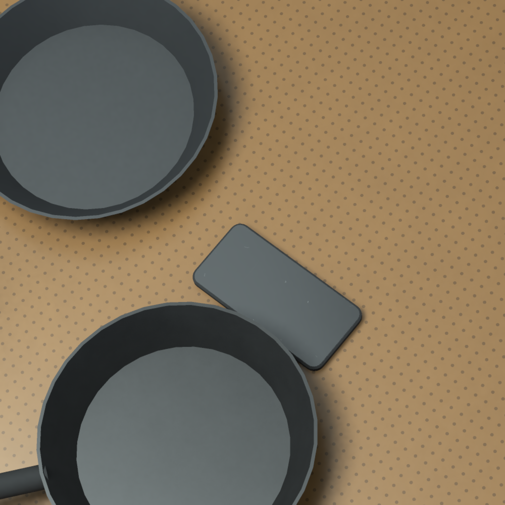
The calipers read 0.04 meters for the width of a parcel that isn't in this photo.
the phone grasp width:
0.06 meters
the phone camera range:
2 meters
